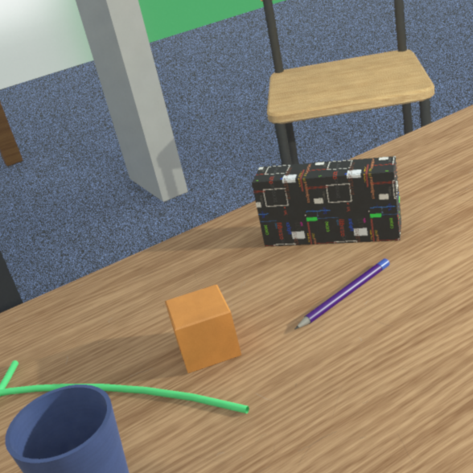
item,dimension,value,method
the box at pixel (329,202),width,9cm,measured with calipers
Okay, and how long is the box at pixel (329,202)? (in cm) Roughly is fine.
15
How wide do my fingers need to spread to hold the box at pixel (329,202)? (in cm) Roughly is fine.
9
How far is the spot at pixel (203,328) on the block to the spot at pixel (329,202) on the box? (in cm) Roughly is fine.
22
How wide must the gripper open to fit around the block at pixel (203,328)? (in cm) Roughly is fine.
5
